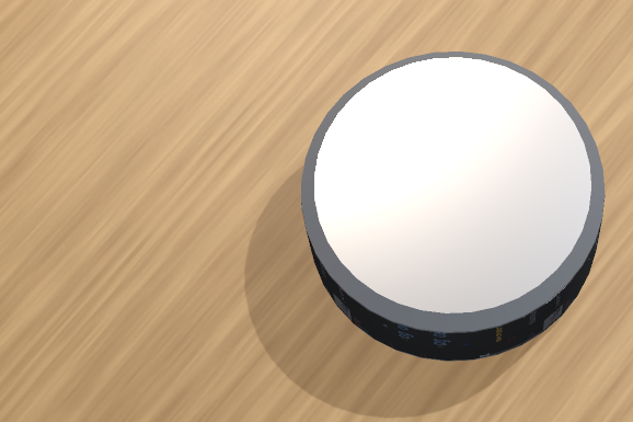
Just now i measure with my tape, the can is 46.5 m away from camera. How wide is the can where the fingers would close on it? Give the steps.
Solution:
46.5 m can't be right, so I'll go by the picture.
Distance from the camera ≈ 46.5 cm
Edge pixels: (308, 235), (602, 176)
Size in pixels = √((602 - 308)² + (235 - 176)²) = 300 px
Focal length ≈ 1680 px
Real size = distance from the camera × size in pixels / focal length = 46.5 × 300 / 1680 = 8.3 cm
